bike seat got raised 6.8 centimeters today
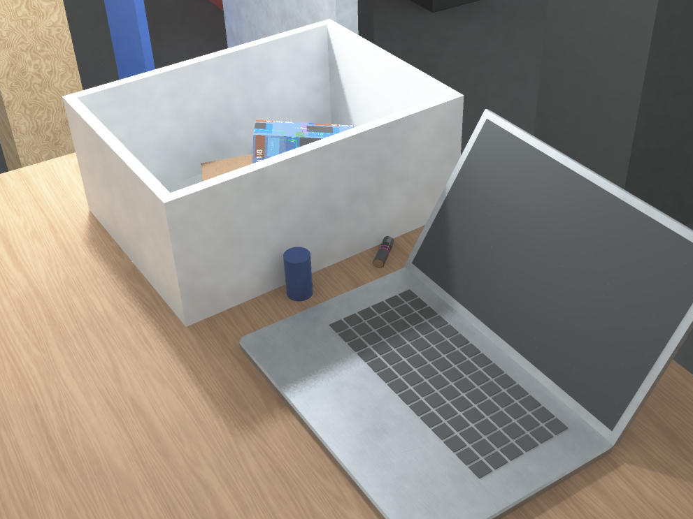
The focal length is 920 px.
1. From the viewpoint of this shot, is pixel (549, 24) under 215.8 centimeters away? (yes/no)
No
